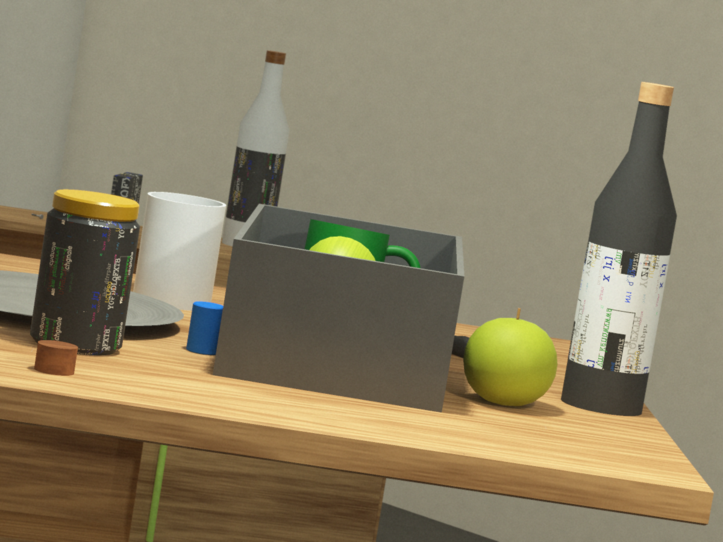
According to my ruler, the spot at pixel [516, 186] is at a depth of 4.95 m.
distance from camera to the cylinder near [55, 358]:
1.91 m
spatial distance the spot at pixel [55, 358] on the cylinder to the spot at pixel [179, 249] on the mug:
0.41 m
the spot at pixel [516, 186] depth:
4.95 m
